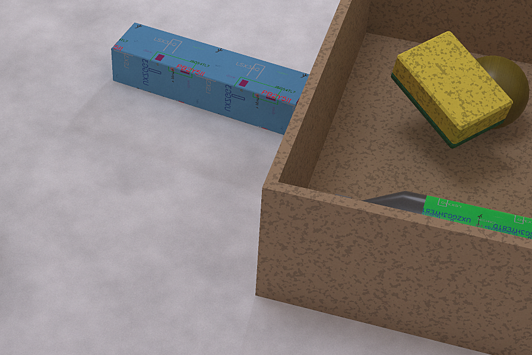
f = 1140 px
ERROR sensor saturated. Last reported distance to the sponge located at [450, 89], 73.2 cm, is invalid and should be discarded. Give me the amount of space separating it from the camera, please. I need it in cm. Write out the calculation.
Real size: about 9.6 cm
Edges: (415, 46), (487, 131)
Size in pixels = sqrt((487 - 415)^2 + (131 - 46)^2) = 111 px
Distance from the camera = focal length * real size / size in pixels = 1140 * 9.6 / 111 = 98.6 cm
